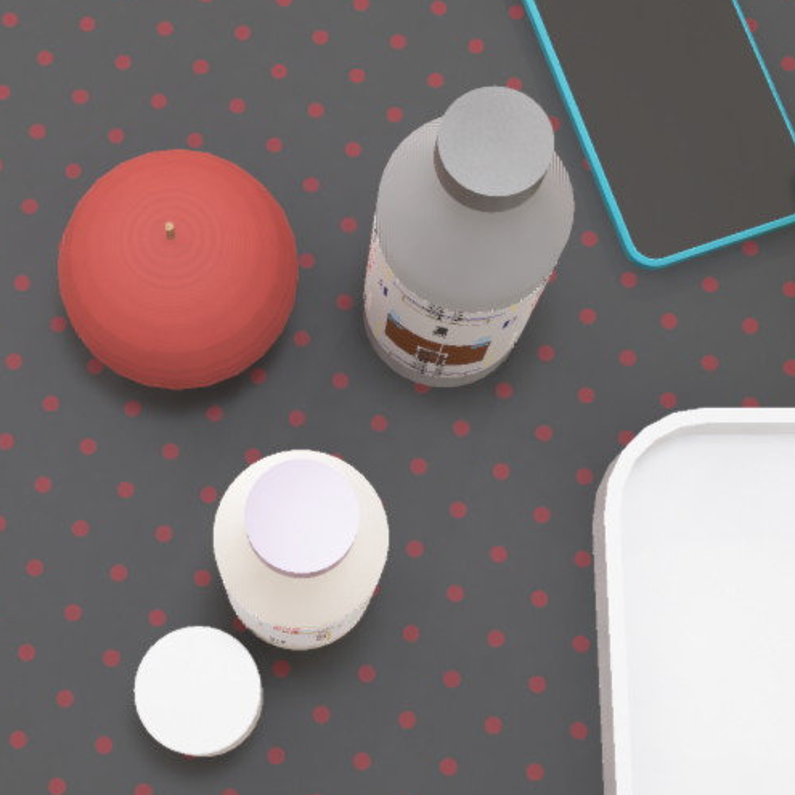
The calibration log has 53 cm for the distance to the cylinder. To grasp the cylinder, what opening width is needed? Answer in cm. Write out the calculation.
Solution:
Depth ≈ 53.0 cm (your figure)
Edge pixels: (135, 691), (260, 691)
Apparent size = 260 − 135 = 125 px
Focal length ≈ 1730 px
Real size = depth × apparent size ÷ focal length = 53.0 × 125 ÷ 1730 = 3.8 cm
